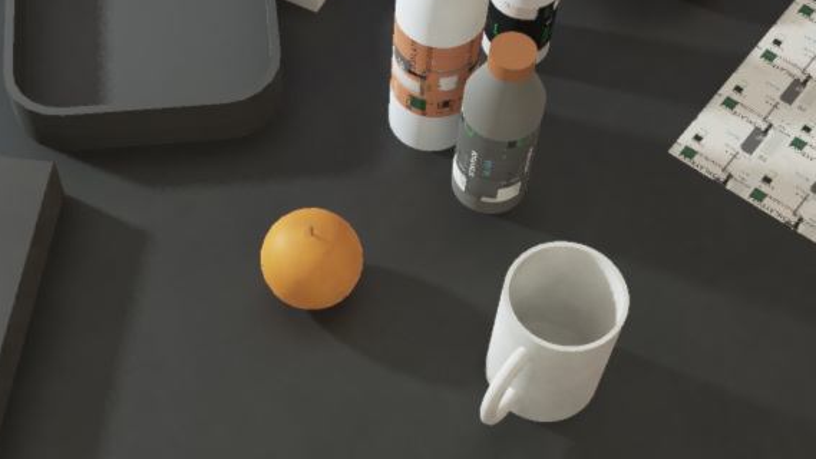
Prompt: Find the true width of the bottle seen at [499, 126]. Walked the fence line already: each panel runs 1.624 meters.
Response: ~0.051 meters

